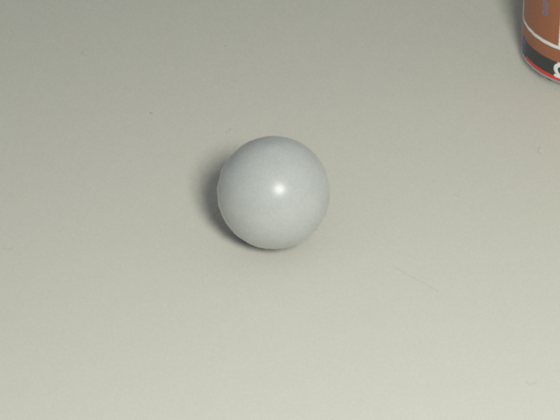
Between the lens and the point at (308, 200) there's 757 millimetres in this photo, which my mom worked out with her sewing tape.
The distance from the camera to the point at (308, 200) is 757 millimetres.
